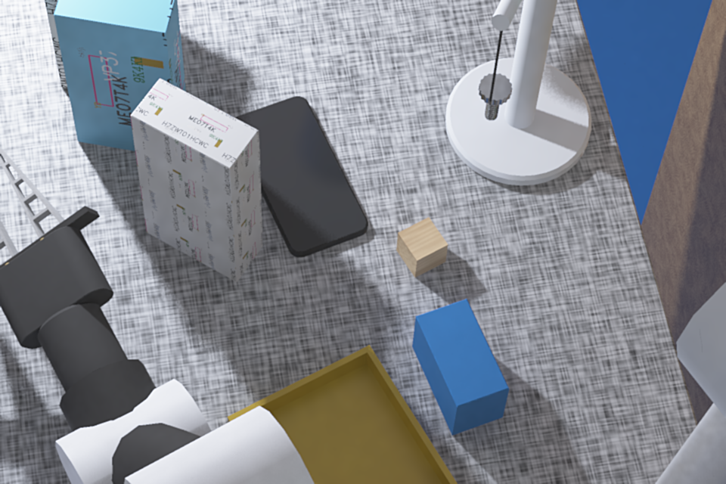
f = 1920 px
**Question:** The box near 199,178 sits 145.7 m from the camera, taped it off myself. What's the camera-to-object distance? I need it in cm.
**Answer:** Roughly 145.7 cm. The 145.7 m figure must have the wrong number or unit.

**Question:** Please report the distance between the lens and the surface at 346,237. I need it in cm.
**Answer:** Approximately 158.8 cm

